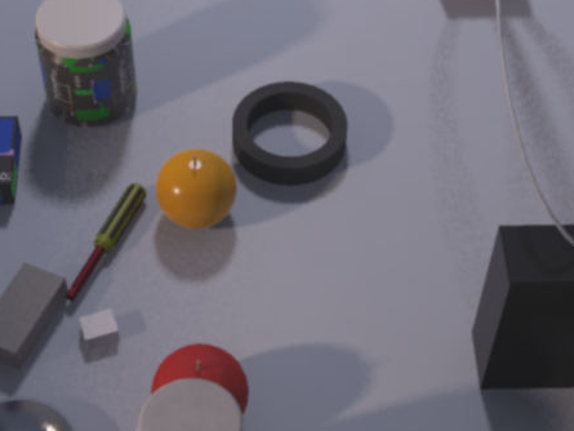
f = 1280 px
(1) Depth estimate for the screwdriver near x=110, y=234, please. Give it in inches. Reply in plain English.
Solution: The depth is 41.5 in.
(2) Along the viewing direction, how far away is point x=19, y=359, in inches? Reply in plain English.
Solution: I'd estimate 38.8 in.
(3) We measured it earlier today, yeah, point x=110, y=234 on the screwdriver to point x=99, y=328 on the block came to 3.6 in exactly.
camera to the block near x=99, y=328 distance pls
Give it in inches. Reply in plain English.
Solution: The camera is 39.7 in from the block near x=99, y=328.
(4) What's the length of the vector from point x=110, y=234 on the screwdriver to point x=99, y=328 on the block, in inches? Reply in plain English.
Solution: Straight line: 3.6 in.
